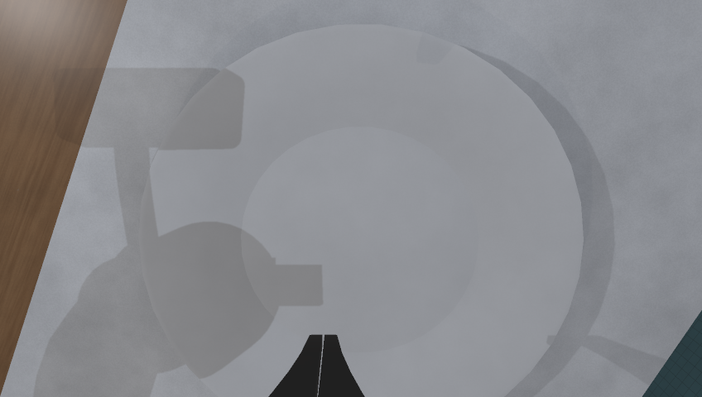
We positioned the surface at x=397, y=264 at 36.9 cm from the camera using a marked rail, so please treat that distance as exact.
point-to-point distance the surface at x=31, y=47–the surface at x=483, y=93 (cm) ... 32.2
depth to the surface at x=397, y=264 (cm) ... 36.9
